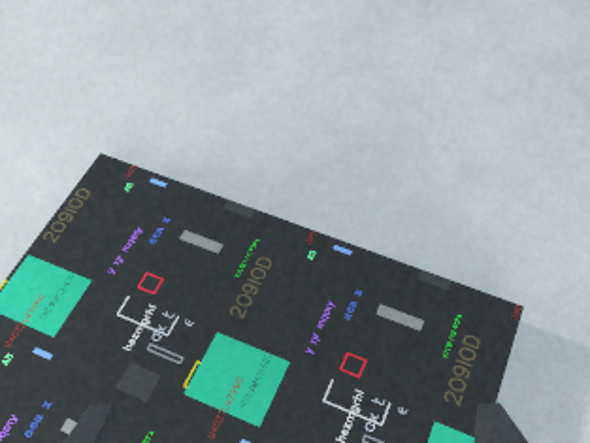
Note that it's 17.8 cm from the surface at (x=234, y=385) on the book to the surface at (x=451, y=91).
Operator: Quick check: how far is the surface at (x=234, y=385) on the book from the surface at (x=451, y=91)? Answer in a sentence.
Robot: Measured point to point, the surface at (x=234, y=385) on the book and the surface at (x=451, y=91) are 17.8 cm apart.
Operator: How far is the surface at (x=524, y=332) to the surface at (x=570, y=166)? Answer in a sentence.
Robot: The straight-line distance between the surface at (x=524, y=332) and the surface at (x=570, y=166) is 8.5 cm.
